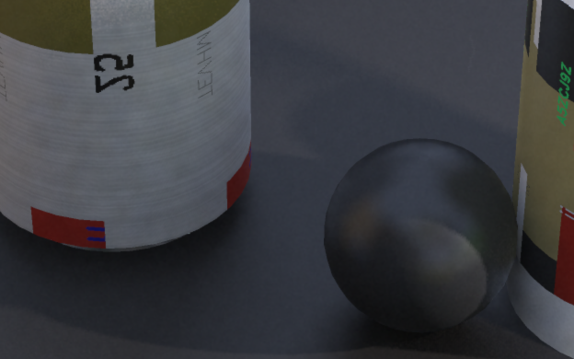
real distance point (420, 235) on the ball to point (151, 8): 75 mm
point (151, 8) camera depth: 494 mm
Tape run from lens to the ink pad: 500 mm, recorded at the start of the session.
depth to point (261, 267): 536 mm
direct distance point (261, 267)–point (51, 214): 50 mm
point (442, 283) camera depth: 493 mm
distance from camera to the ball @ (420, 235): 490 mm
